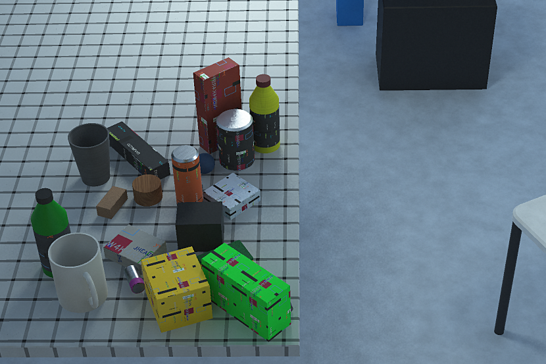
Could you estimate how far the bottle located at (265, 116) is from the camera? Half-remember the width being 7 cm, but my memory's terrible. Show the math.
True size ≈ 6.0 cm
Opposite edges: (250, 114), (279, 113)
Apparent size = √((279 - 250)² + (114 - 113)²) = 29 px
Focal length ≈ 1040 px
Depth = focal length · true size / apparent size = 1040 · 6.0 / 29 = 215.2 cm
